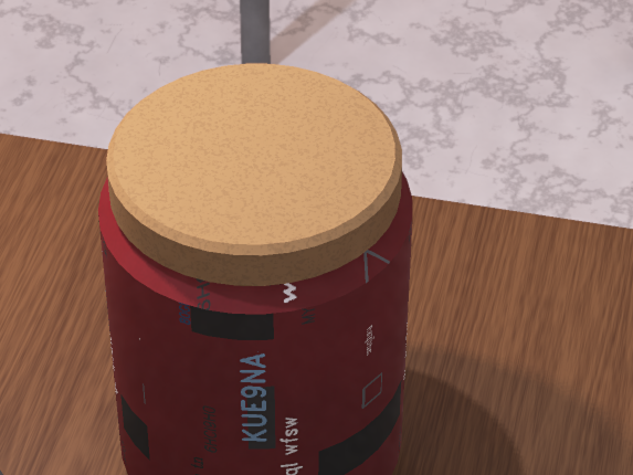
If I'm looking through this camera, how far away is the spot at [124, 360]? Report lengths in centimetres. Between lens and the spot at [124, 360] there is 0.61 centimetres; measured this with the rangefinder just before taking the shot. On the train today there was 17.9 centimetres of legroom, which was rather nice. I think there's been a mix-up: it looks like 56.1 centimetres, not 0.61 centimetres.
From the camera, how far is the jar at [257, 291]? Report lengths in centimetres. ~51.8 centimetres
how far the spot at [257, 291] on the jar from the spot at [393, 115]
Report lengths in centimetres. ~131.9 centimetres
